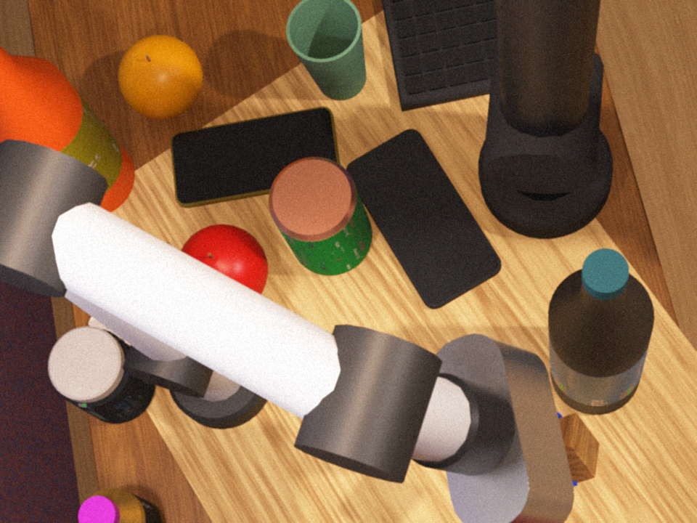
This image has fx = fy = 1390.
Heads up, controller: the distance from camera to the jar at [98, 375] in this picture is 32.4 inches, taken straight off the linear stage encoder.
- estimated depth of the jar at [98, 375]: 32.4 inches
